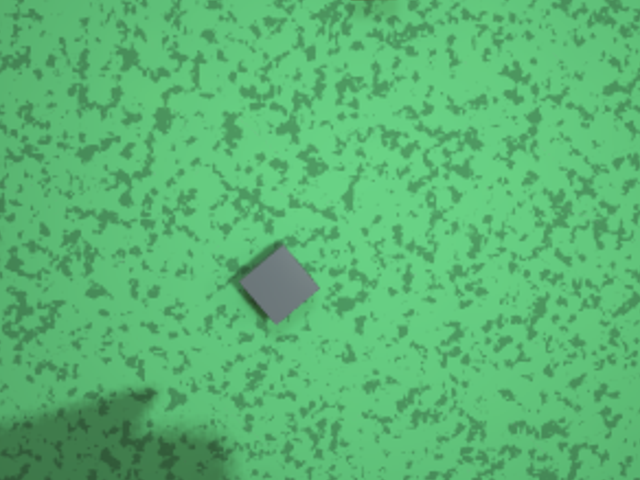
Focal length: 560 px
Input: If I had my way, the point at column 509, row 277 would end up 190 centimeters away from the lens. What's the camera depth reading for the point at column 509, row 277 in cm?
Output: approx. 39.8 centimeters
